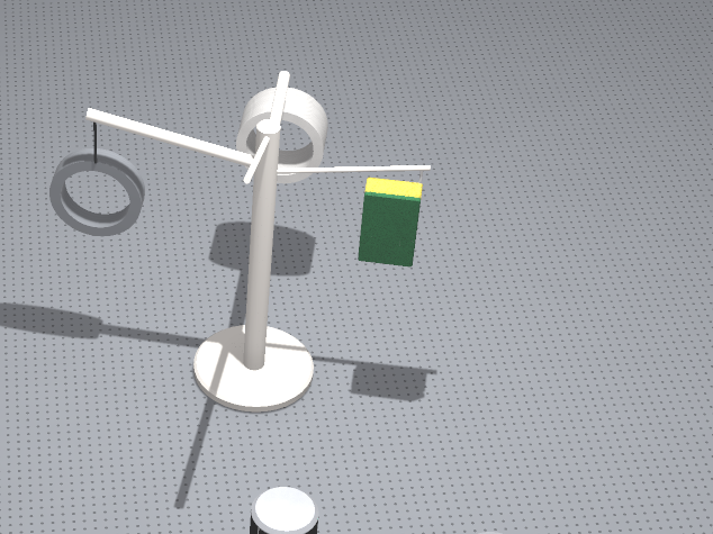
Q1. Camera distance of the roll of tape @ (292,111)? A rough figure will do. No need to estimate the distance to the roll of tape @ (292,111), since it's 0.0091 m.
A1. That 0.0091 m doesn't fit this picture. I'd estimate 2 m.

